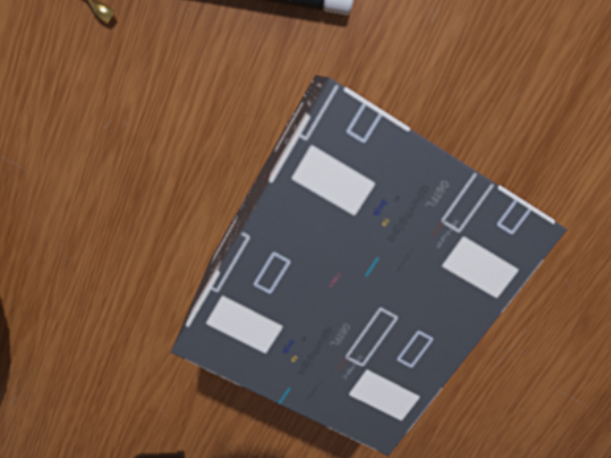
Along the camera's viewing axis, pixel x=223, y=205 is 24.6 cm out.
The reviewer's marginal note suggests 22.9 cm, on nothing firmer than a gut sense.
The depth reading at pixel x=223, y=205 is 24.6 cm.
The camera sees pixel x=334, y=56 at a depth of 22.7 cm.
